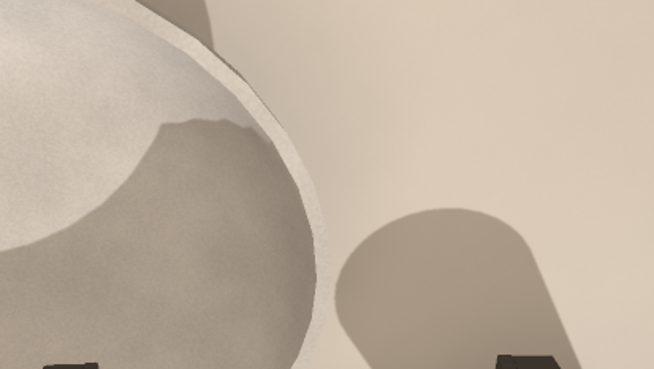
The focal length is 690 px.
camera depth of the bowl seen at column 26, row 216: 17 centimetres
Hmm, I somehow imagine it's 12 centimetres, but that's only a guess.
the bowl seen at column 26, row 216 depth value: 17 centimetres
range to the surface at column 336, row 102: 16 centimetres
